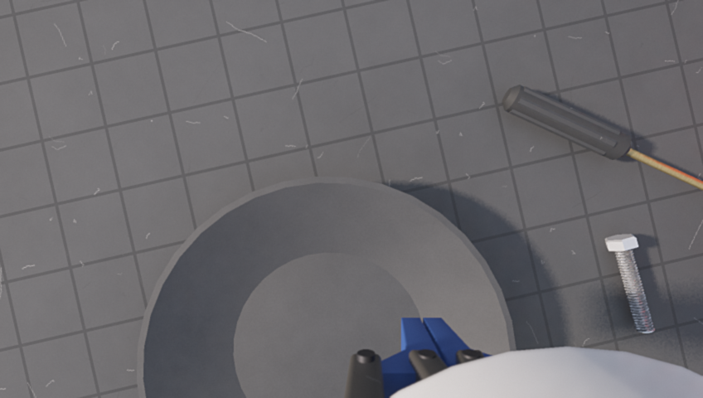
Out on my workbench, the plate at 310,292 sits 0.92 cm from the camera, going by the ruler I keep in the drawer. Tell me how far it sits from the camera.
Roughly 18.9 cm. The 0.92 cm figure must have the wrong number or unit.
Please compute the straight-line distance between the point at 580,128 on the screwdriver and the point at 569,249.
Approx. 6.4 cm.
